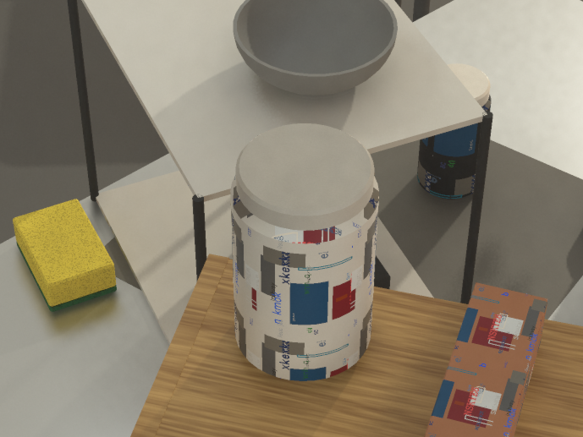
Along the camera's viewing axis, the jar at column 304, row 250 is 87.7 centimetres out.
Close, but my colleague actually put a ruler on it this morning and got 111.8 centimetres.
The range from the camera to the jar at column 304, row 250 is 111.8 centimetres.
